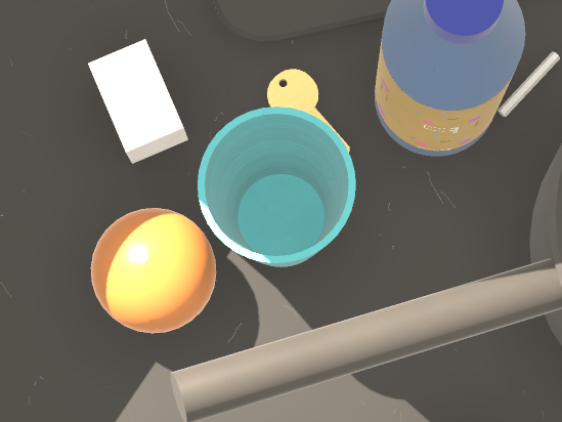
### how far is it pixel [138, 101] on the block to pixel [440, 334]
Approximately 189mm

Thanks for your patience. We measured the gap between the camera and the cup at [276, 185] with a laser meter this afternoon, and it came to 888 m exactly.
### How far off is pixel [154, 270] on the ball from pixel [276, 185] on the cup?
Approximately 88mm

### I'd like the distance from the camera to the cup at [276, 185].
888 m can't be right. It looks like about 888mm.

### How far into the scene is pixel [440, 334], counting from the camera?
Approximately 777mm

